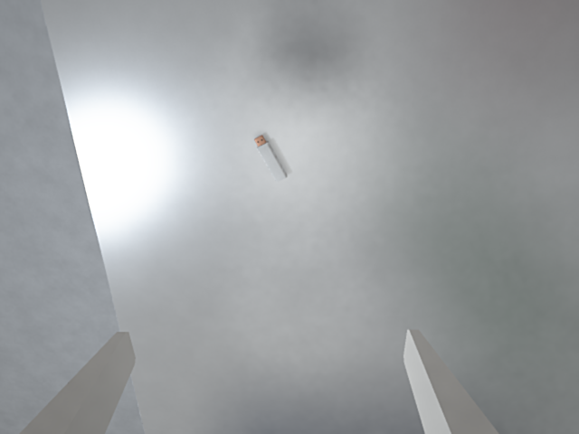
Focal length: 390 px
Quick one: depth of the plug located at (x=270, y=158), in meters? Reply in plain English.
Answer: I'd estimate 0.331 meters.
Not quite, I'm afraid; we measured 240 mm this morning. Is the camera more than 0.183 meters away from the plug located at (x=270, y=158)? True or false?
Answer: true
